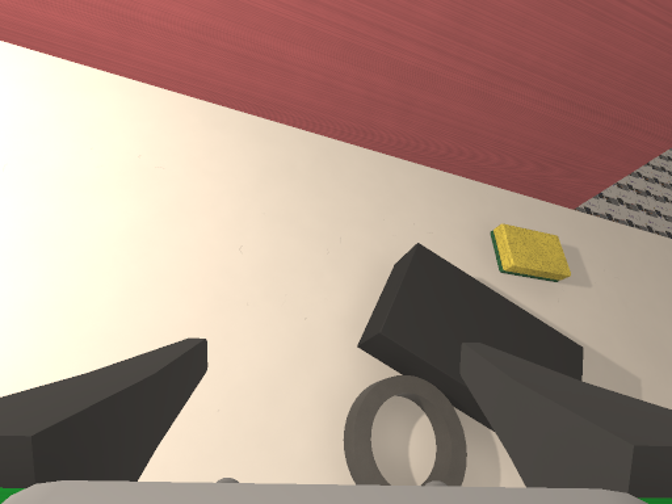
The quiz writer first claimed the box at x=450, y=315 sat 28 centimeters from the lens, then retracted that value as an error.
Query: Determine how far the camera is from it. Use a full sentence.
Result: Seen from the camera, the box at x=450, y=315 lies at a depth of 32.8 centimeters.
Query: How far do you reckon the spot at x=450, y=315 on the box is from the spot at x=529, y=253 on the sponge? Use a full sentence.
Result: A string stretched from the spot at x=450, y=315 on the box to the spot at x=529, y=253 on the sponge would measure 19.5 centimeters.
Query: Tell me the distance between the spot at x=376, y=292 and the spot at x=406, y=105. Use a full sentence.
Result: The distance from the spot at x=376, y=292 to the spot at x=406, y=105 is 47.6 centimeters.
